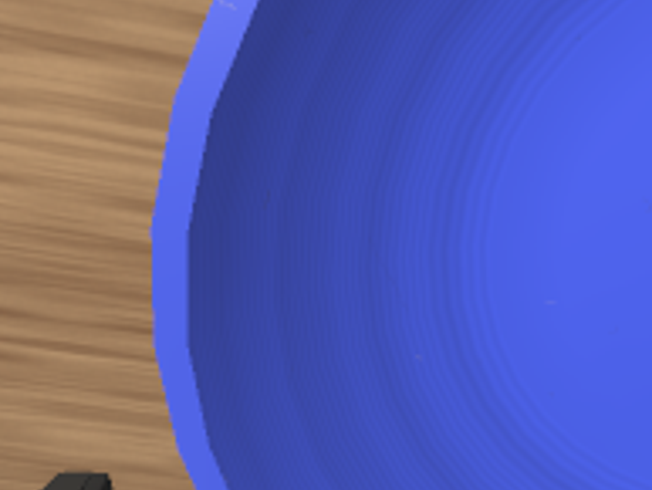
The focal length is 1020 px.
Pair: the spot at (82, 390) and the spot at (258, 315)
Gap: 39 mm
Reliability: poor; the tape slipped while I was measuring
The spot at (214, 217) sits 93 mm from the camera.
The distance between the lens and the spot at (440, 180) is 110 mm.
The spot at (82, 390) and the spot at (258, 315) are 42 mm apart.
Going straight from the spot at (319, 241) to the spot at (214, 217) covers 15 mm.
